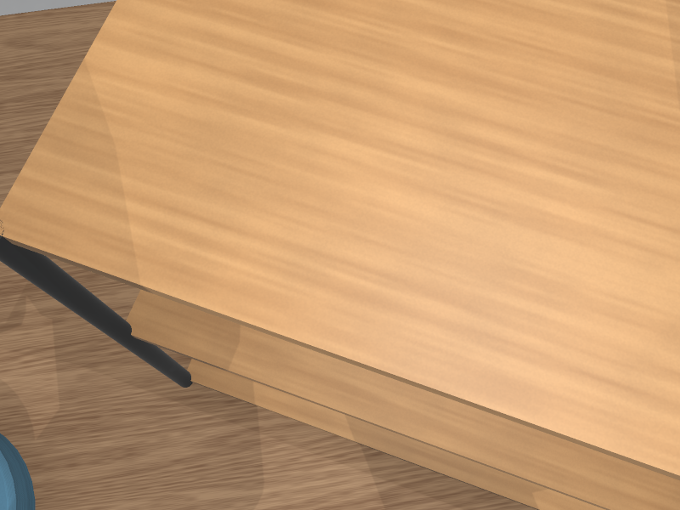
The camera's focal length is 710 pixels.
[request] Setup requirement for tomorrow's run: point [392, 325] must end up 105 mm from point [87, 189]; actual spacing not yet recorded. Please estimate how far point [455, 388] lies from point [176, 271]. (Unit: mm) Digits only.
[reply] 91
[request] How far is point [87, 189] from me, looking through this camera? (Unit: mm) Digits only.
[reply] 228
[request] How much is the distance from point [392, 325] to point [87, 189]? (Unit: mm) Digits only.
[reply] 107
